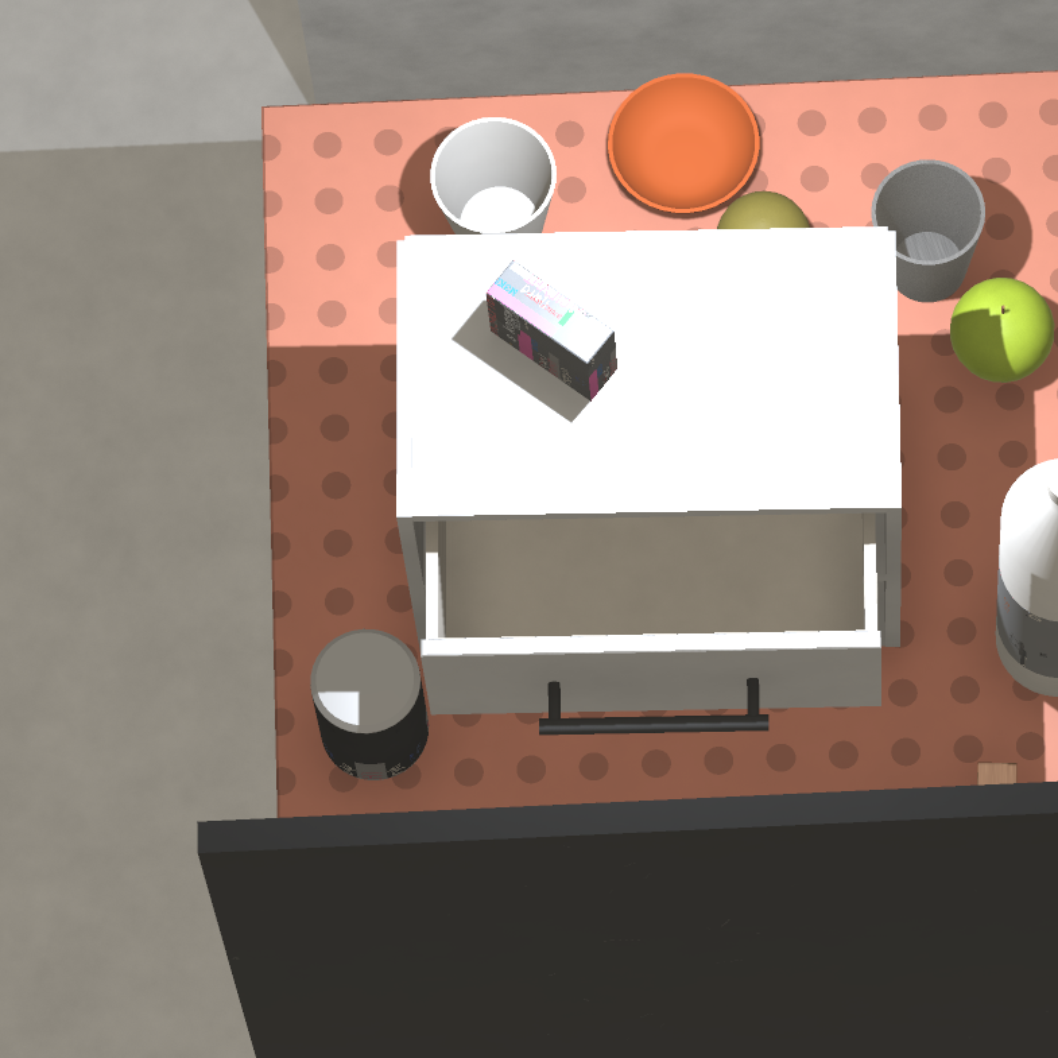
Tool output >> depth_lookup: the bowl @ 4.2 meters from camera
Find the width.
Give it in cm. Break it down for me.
Distance ≈ 420.0 cm (from the question)
Opposite edges: (608, 142), (758, 142)
Size in pixels = 758 - 608 = 150 px
Focal length ≈ 7380 px
Actual size = distance * size in pixels / focal length = 420.0 * 150 / 7380 = 8.5 cm
